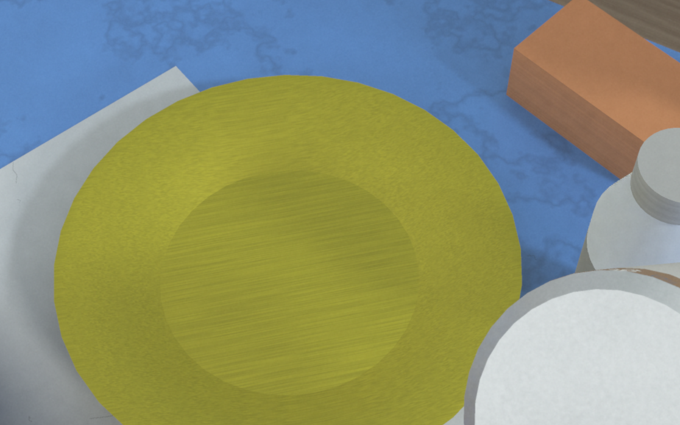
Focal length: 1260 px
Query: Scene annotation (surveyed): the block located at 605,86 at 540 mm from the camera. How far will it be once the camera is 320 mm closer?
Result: 220 mm
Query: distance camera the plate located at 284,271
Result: 524 mm
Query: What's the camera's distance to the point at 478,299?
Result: 504 mm
